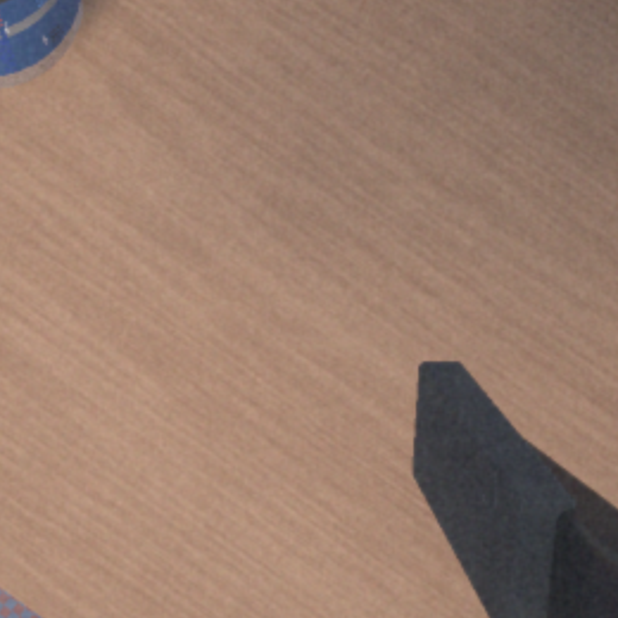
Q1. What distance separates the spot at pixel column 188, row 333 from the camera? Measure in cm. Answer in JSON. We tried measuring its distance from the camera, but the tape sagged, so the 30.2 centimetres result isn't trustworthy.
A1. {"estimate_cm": 34.7}

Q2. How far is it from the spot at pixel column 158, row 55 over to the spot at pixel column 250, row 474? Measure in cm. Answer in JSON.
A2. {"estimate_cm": 14.5}

